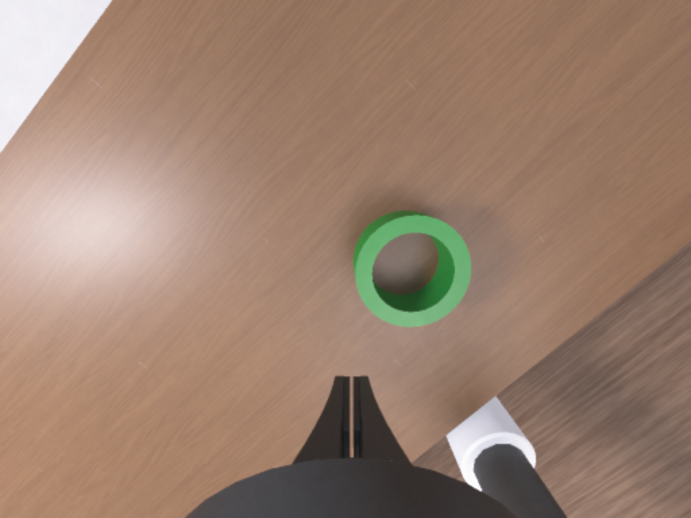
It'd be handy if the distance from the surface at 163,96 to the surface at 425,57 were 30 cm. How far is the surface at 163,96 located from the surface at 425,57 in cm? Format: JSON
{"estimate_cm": 24.5}
